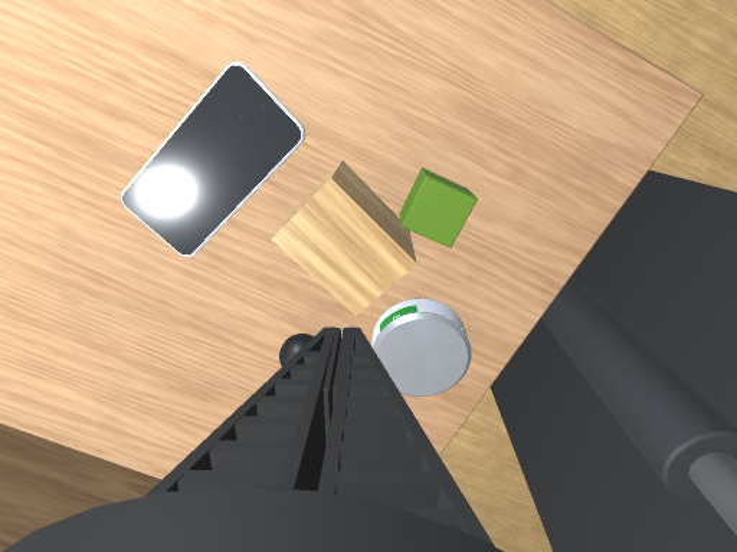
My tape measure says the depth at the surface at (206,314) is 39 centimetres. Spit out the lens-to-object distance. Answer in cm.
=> 39
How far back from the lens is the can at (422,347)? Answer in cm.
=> 35.6
